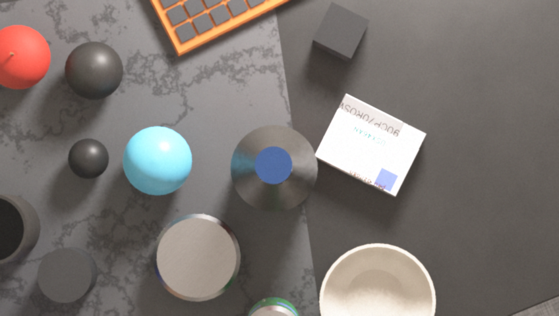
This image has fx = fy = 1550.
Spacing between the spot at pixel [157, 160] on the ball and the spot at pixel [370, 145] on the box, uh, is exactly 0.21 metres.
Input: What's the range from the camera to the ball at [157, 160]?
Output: 1.48 metres
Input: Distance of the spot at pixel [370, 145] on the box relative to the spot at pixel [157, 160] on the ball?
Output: 0.21 metres
